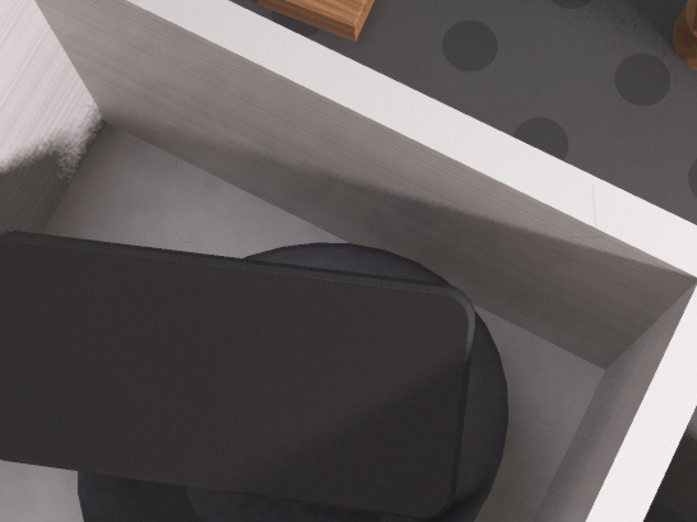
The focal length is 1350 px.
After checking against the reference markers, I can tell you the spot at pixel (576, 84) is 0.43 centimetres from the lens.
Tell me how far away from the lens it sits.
It looks closer to 57.6 centimetres, so I'd double-check that 0.43 centimetres.
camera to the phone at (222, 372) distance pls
approximately 42.5 centimetres
